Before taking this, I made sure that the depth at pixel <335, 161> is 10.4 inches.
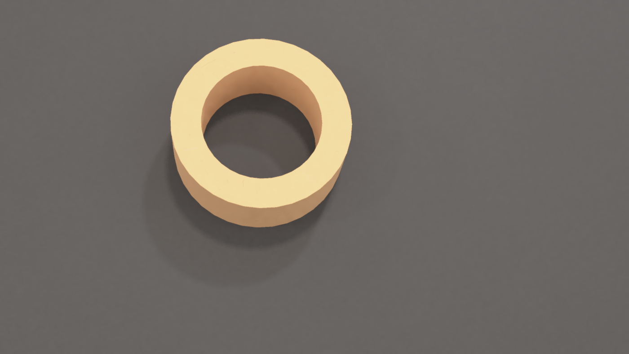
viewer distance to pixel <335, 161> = 10.4 inches
